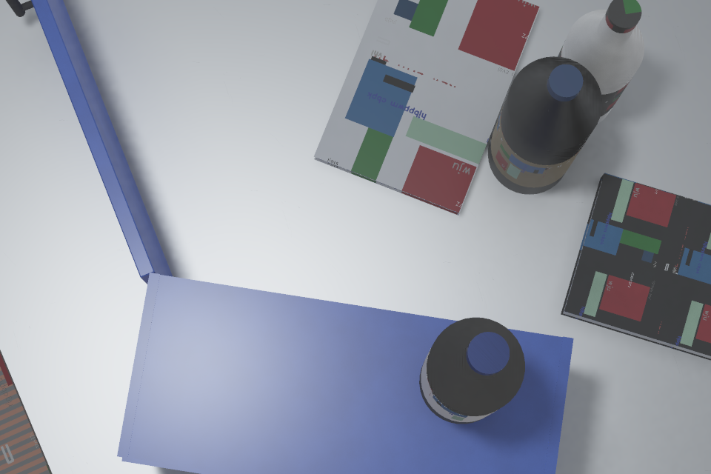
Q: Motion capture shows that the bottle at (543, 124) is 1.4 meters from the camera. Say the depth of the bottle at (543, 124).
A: That's 1.4 meters.
